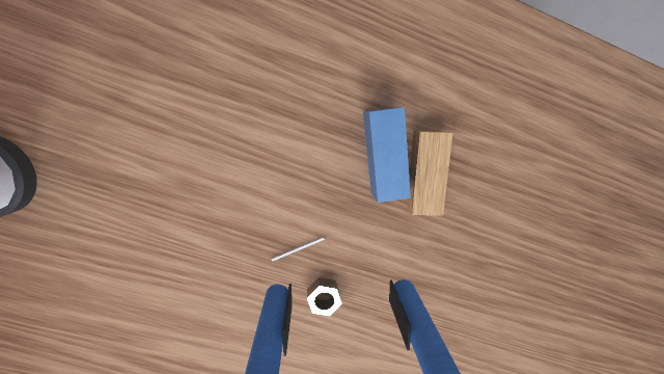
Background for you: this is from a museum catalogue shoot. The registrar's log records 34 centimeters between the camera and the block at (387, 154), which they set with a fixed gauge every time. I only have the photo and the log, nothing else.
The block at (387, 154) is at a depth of 34 centimeters.
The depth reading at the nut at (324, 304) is 41 centimeters.
